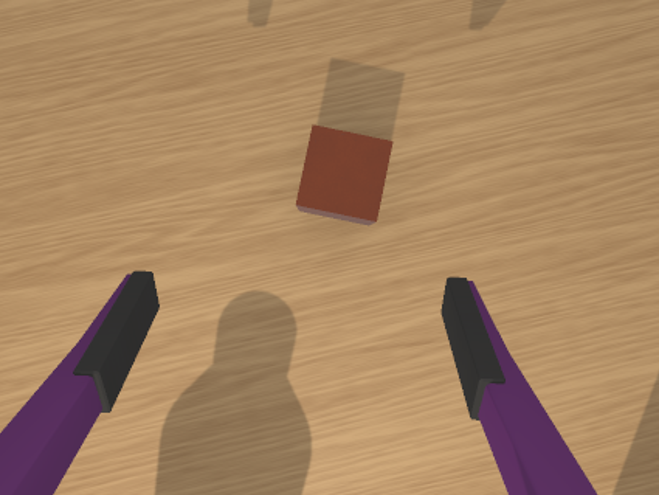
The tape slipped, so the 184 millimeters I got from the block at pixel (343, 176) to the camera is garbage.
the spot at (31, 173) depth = 277 millimeters
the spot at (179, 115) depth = 278 millimeters
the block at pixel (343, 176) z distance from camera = 239 millimeters
